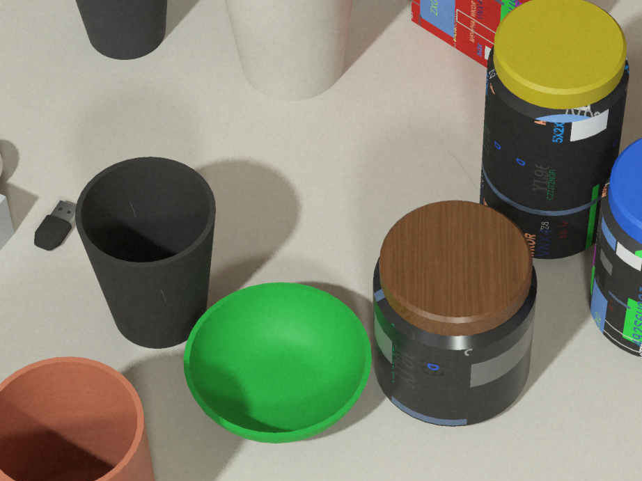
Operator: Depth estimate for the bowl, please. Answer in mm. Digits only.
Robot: 1135
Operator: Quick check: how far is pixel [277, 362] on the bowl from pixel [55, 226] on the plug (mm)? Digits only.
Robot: 152
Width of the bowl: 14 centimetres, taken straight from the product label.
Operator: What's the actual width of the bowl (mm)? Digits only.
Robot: 140
